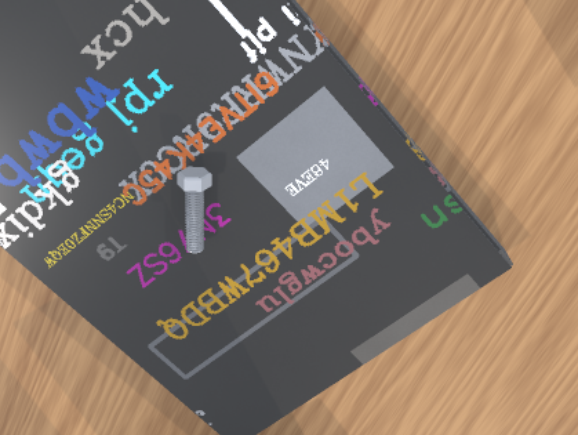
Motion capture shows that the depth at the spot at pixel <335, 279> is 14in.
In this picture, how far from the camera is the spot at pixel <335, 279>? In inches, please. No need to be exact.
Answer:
14in
